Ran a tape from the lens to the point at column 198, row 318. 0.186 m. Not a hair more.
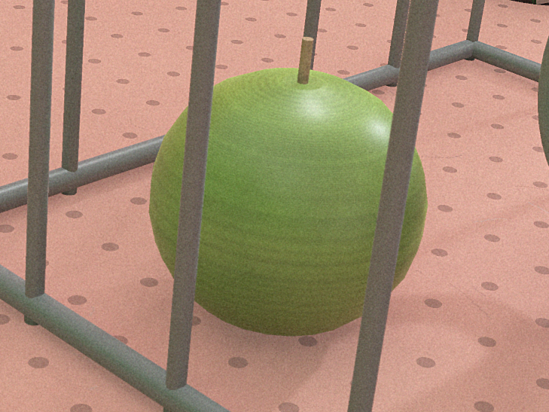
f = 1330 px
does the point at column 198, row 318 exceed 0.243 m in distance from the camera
no
